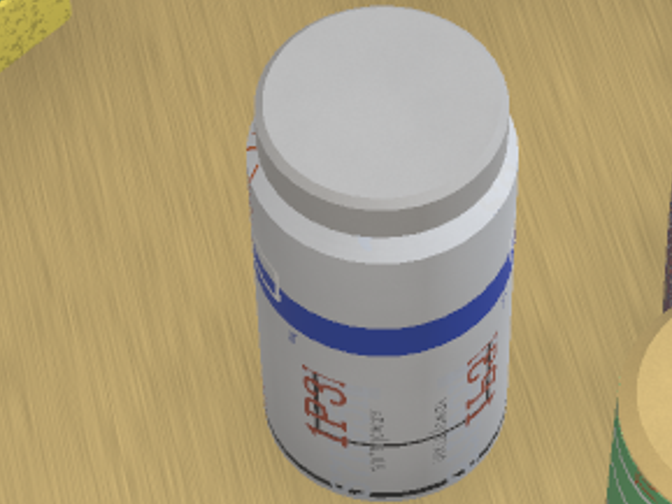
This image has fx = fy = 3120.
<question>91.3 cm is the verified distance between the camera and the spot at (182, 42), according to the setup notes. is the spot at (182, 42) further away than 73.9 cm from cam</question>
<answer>yes</answer>
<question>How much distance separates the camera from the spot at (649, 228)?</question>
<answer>87.3 cm from the camera.</answer>
